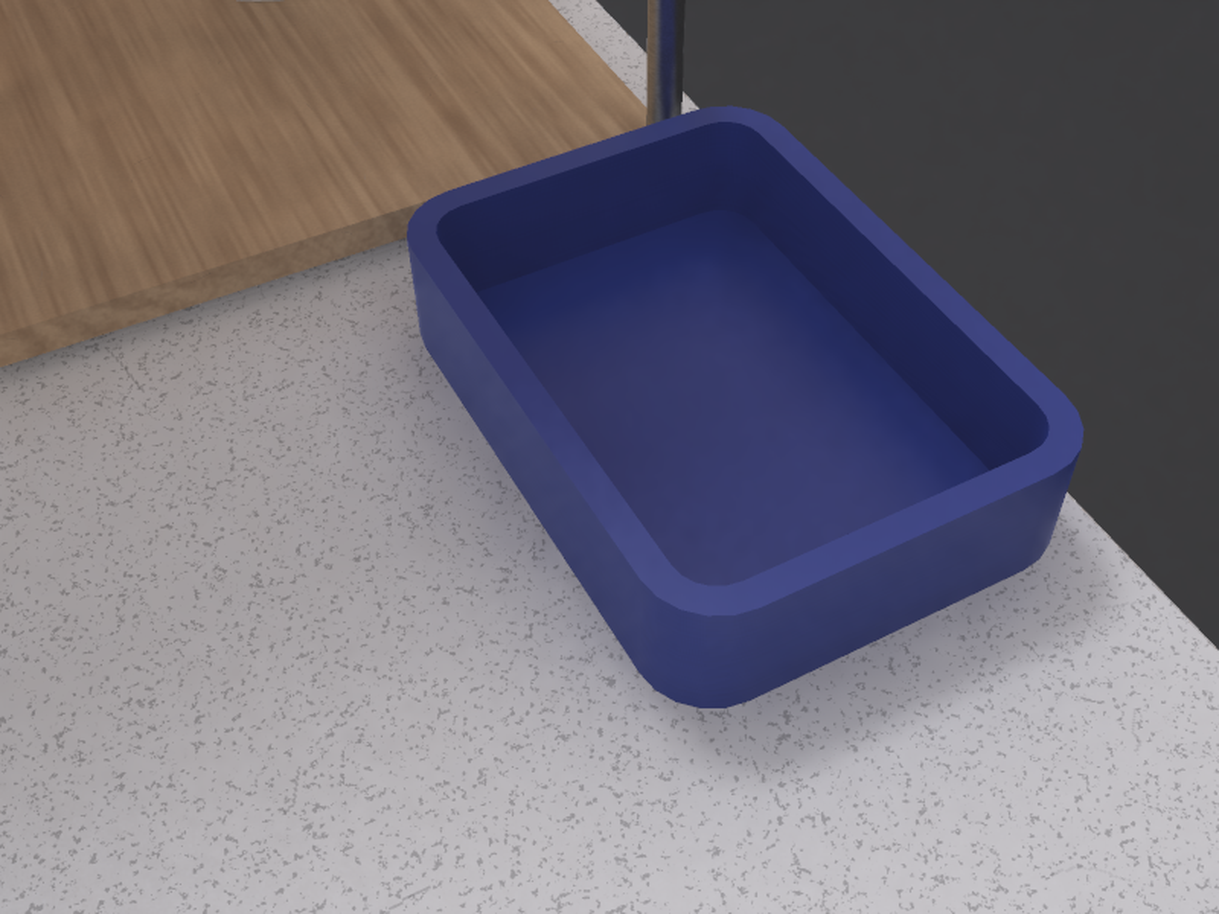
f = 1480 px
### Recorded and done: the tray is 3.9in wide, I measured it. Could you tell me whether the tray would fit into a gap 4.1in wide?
Yes

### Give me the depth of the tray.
Approx. 12.9in

